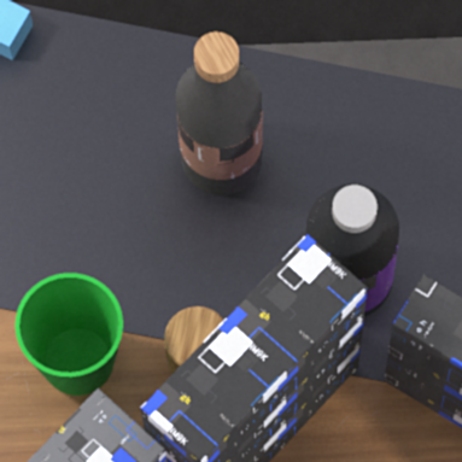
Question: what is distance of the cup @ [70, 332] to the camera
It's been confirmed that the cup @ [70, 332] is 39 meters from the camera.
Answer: 39 meters can't be right. It looks like about 2.31 meters.

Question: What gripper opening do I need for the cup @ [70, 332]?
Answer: 0.08 meters or so.

